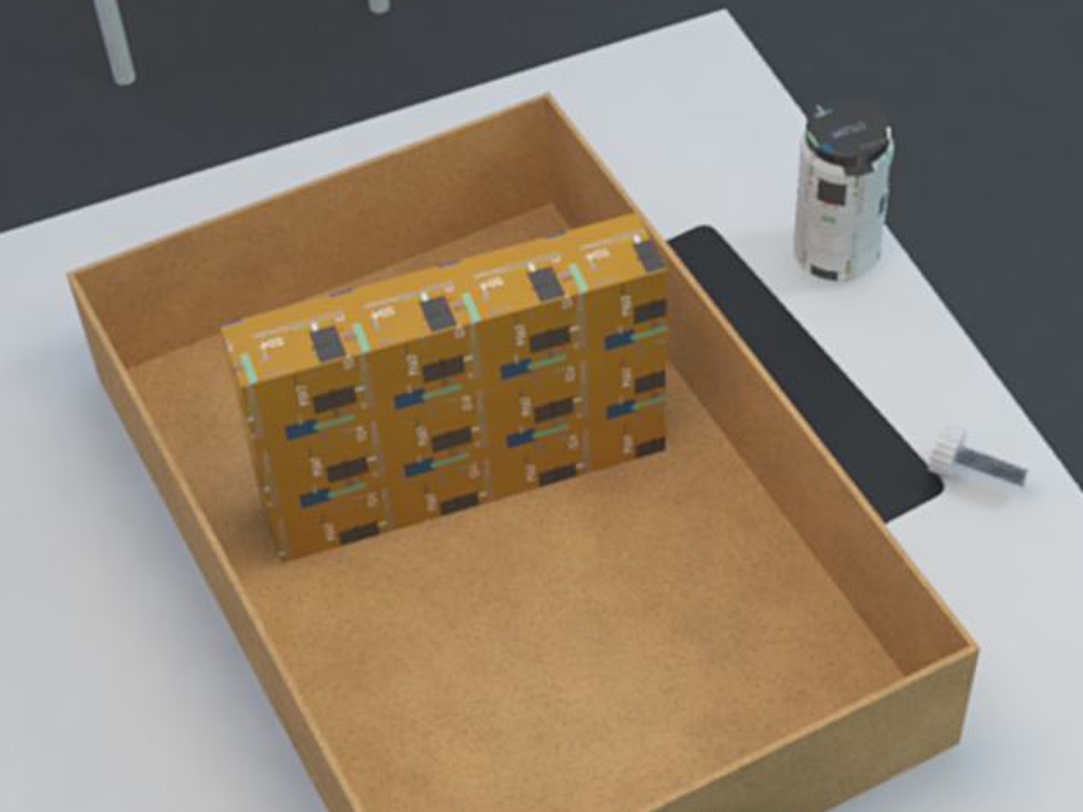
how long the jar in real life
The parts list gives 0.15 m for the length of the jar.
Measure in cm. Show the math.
Physical size: about 15.0 cm (given)
Answer: 15.0 cm
